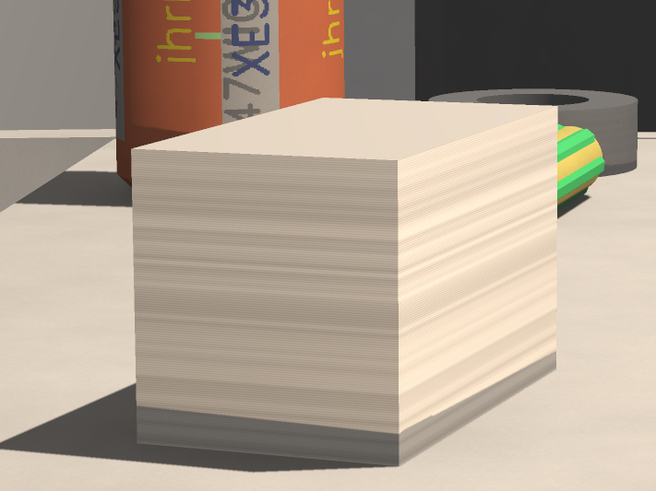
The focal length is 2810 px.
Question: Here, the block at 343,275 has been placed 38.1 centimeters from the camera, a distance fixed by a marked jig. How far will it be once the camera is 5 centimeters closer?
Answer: It works out to 33.1 centimeters.

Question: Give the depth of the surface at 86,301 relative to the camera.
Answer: 50.9 centimeters from the camera.

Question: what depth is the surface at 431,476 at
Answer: That's 37.6 centimeters.

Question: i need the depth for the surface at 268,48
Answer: 61.7 centimeters.

